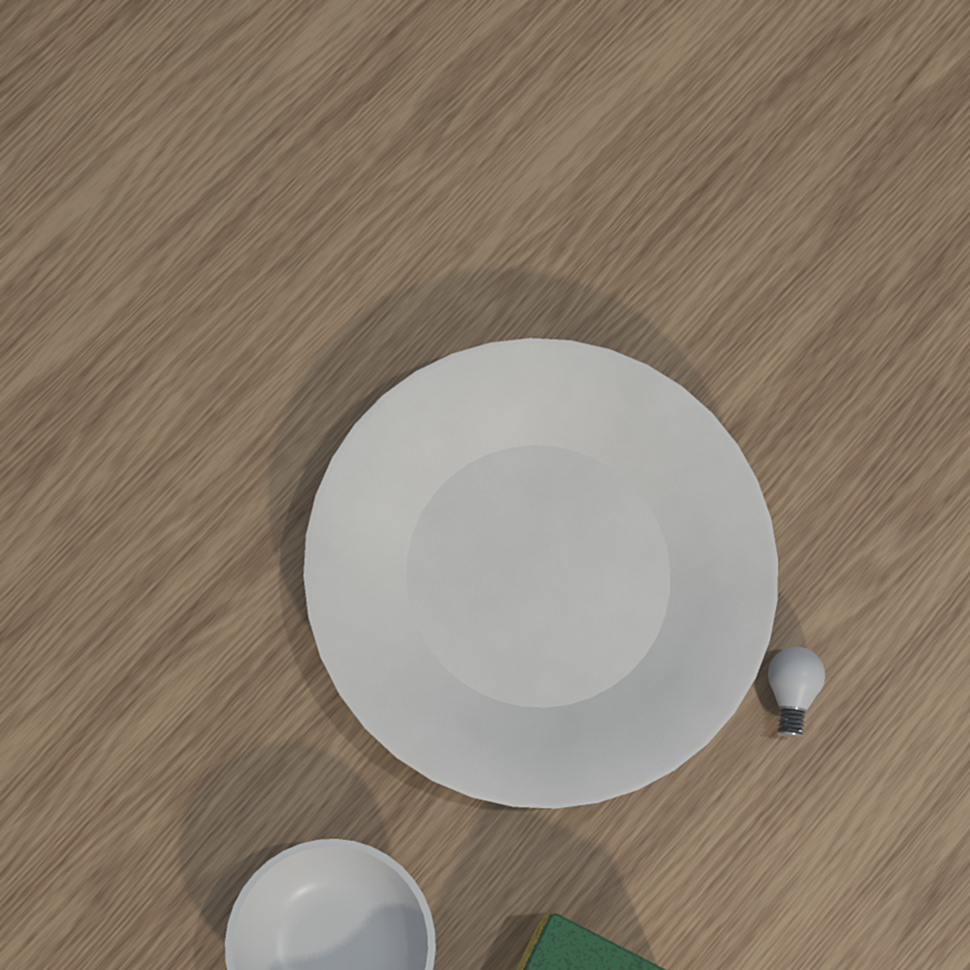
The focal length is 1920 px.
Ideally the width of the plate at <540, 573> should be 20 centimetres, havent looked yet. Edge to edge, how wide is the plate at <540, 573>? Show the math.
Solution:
Depth ≈ 81.9 cm
Edge pixels: (304, 573), (777, 573)
Size in pixels = 777 - 304 = 473 px
Actual size = depth * size in pixels / focal length = 81.9 * 473 / 1920 = 20.2 cm
